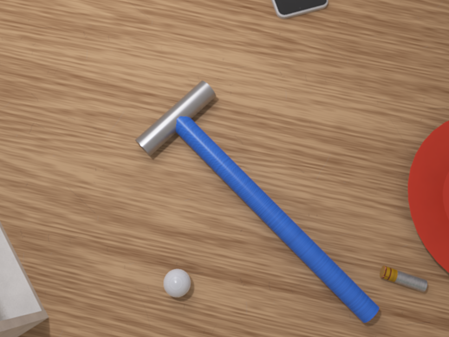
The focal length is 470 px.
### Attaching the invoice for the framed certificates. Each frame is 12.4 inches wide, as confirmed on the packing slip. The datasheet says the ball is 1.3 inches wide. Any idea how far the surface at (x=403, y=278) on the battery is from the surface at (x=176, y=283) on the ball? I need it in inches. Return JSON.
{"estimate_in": 11.5}

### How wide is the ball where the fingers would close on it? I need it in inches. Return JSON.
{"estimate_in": 1.3}

